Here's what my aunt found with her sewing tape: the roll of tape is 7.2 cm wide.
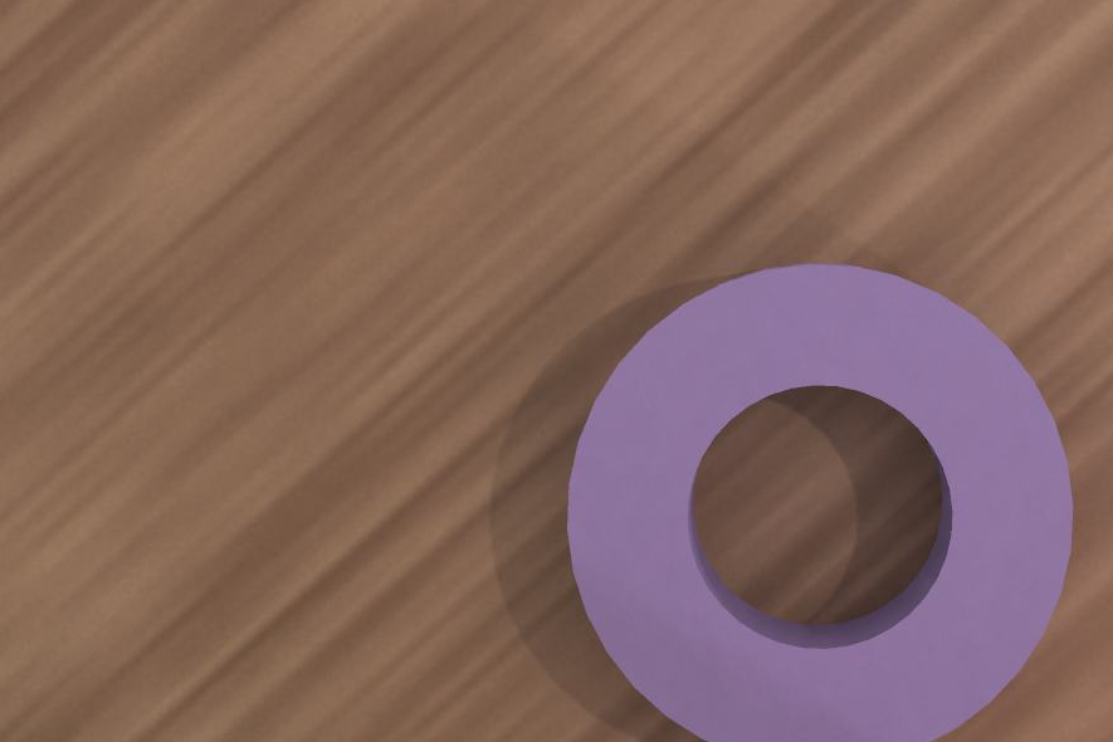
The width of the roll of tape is 7.2 cm.
